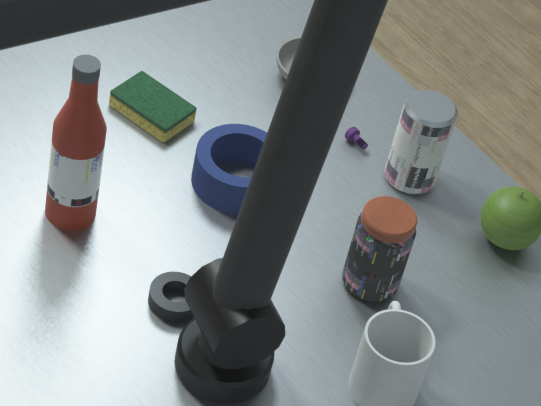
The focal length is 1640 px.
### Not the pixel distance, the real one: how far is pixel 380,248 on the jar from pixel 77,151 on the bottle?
It comes to 1.2 ft.

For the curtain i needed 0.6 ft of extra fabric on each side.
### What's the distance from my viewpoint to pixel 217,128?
Pixel 217,128 sits about 6.6 ft away.

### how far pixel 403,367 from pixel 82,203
The distance is about 1.4 ft.

